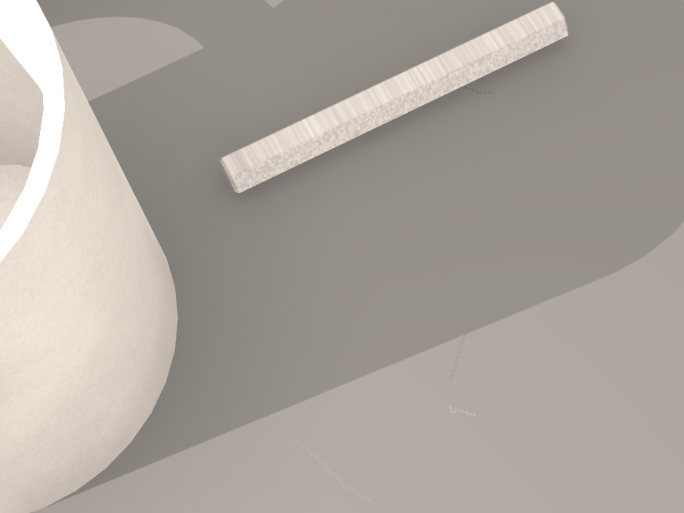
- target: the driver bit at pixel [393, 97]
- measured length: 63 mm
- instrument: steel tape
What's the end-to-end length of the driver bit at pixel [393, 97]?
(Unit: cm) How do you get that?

Physical size: about 6.3 cm (as stated)
So the length is 6.3 cm.
